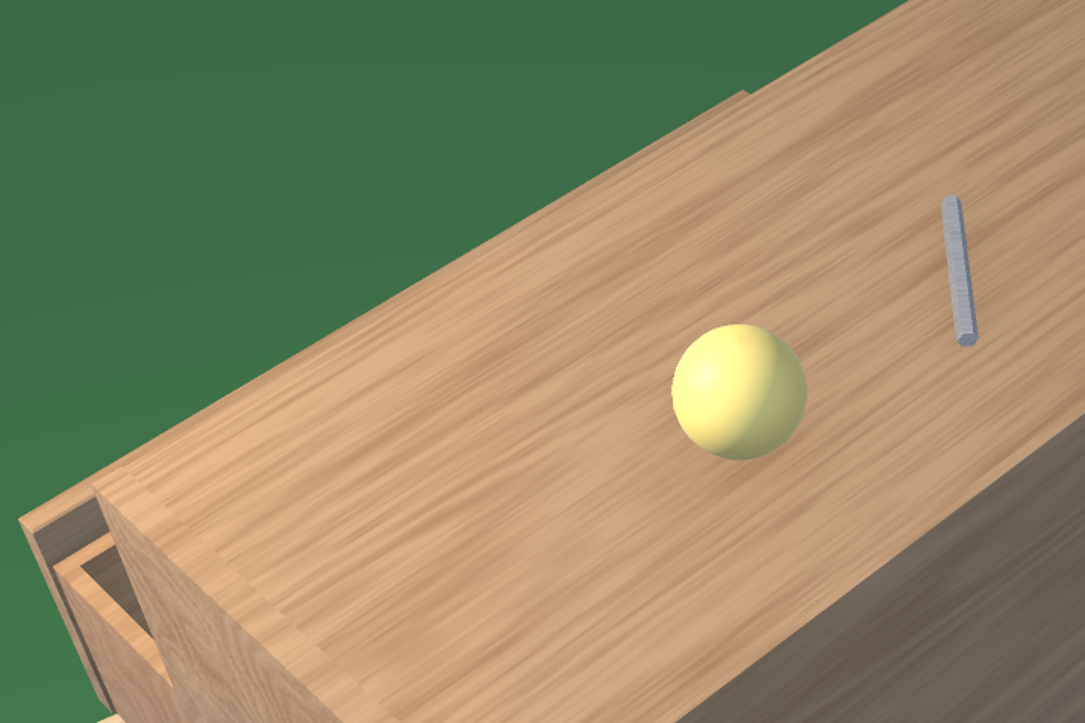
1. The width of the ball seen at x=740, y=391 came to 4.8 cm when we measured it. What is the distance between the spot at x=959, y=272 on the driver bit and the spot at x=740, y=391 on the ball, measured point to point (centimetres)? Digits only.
13.8
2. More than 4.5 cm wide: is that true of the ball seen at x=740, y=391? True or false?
True
